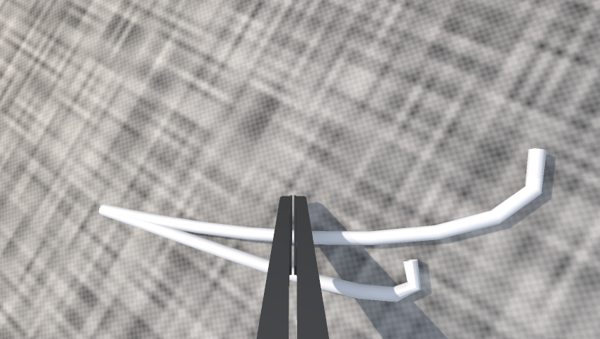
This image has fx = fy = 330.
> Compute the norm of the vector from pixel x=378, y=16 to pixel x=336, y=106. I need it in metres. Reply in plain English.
Just about 0.04 m.
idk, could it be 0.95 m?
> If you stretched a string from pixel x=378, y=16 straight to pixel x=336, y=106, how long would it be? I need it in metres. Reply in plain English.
Roughly 0.04 m in a straight line.
